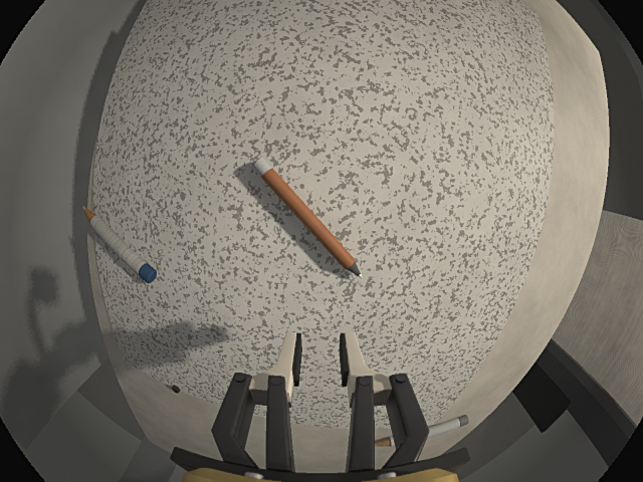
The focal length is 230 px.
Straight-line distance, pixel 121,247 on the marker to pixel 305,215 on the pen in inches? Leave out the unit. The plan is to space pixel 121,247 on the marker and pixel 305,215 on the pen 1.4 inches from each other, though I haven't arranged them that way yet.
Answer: 6.3
